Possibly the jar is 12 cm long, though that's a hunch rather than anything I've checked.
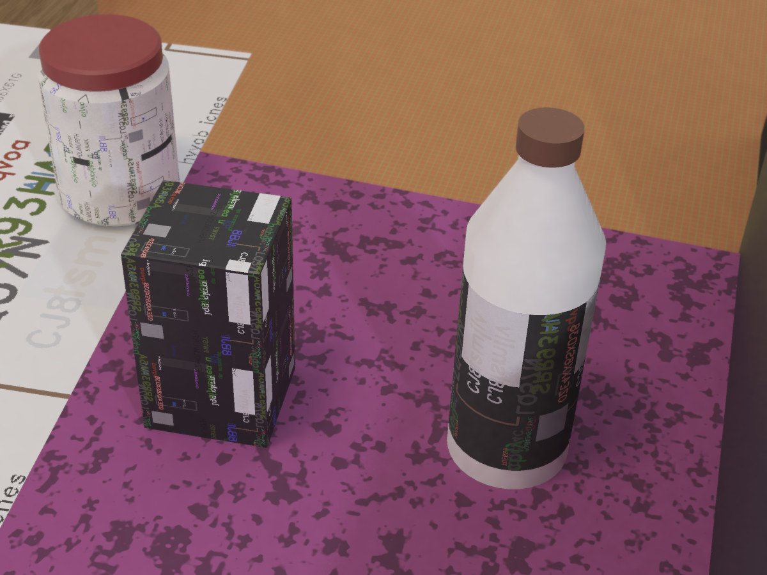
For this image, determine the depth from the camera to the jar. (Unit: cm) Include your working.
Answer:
True span ≈ 13.8 cm
Edges: (97, 15), (118, 225)
Span in the image = sqrt((118 - 97)^2 + (225 - 15)^2) = 211 px
Focal length ≈ 1240 px
Depth = focal length * true span / span in the image = 1240 * 13.8 / 211 = 81.1 cm
